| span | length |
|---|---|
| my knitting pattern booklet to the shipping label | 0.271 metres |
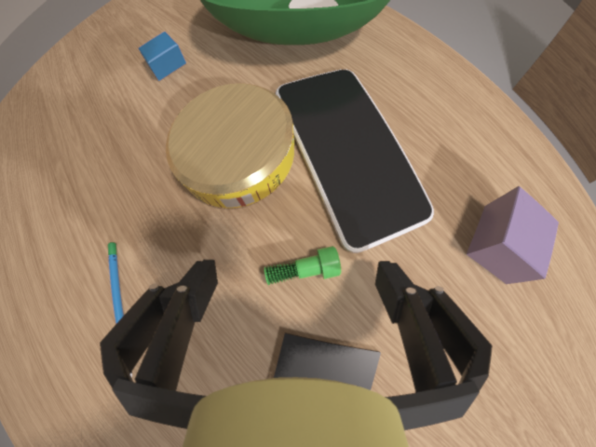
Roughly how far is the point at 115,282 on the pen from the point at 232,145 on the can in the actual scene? 0.128 metres
